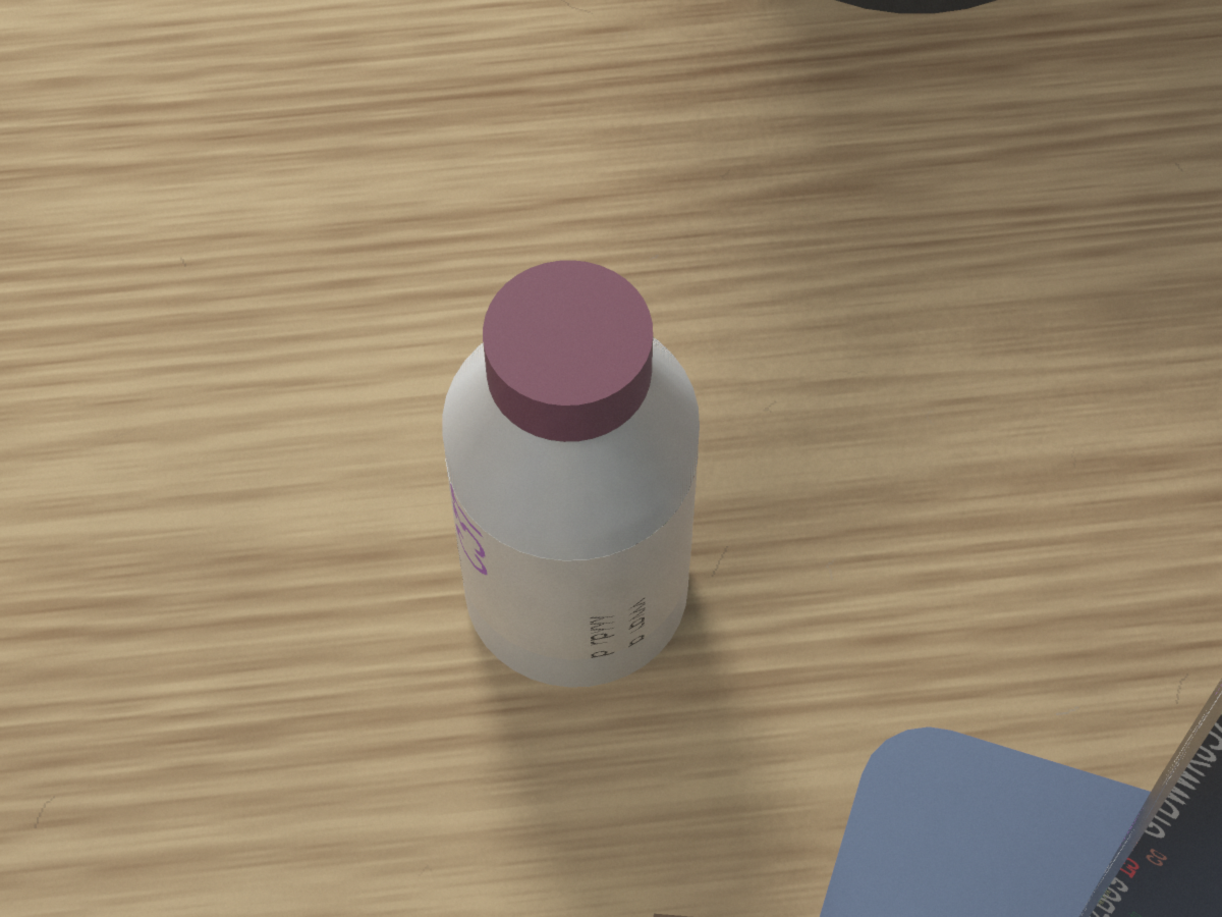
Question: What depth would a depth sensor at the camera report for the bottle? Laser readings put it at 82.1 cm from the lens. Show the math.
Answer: Depth = 82.1 cm, as given
So the depth is 82.1 cm.
